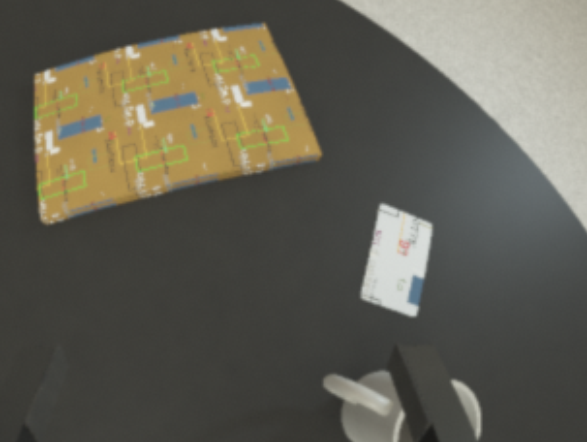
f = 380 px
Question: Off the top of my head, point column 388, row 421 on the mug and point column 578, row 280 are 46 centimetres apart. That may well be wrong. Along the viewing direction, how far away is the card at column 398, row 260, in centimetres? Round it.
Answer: It's about 32 centimetres away.

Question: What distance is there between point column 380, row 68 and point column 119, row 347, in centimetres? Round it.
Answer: Estimated: 37 centimetres.

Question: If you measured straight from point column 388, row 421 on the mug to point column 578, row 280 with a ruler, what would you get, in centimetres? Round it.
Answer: They're about 34 centimetres apart.

